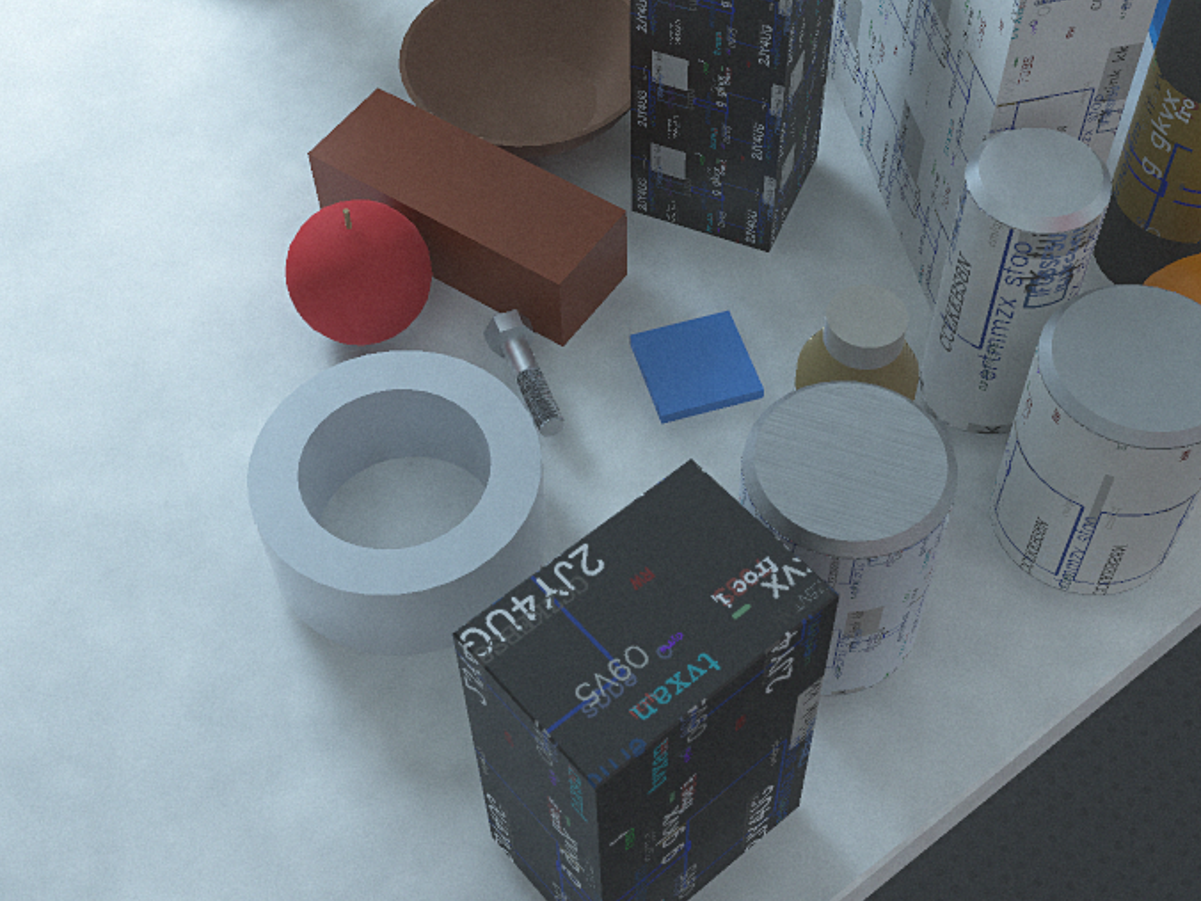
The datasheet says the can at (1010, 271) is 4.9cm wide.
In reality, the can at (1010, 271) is 4.9cm wide.
